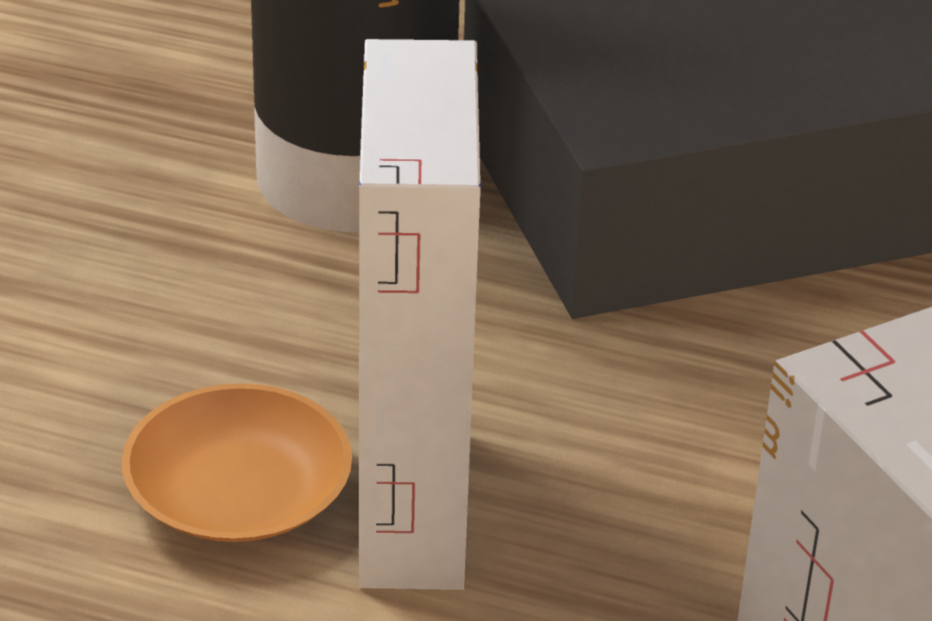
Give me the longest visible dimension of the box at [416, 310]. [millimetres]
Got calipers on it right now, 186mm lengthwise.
186mm
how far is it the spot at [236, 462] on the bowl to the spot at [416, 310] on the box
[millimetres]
around 146mm
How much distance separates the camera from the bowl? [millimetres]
around 869mm
